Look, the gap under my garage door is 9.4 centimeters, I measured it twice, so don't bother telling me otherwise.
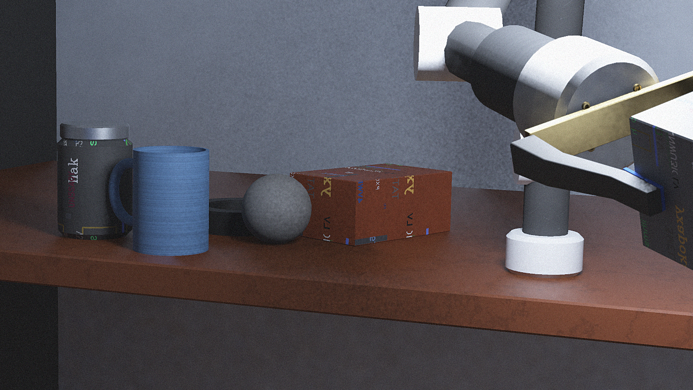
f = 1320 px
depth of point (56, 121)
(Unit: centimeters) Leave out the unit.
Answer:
196
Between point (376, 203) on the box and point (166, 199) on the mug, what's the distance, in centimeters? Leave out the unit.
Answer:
21
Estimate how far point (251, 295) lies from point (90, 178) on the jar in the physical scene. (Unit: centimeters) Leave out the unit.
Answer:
23
